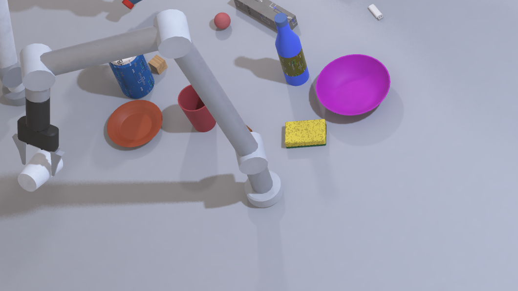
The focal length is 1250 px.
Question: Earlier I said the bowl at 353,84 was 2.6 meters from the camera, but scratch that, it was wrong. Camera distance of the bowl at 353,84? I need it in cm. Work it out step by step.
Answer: Actual span ≈ 17.8 cm
Edges: (315, 84), (389, 84)
Apparent span = 389 - 315 = 74 px
Distance from the camera = focal length * actual span / apparent span = 1250 * 17.8 / 74 = 300.7 cm
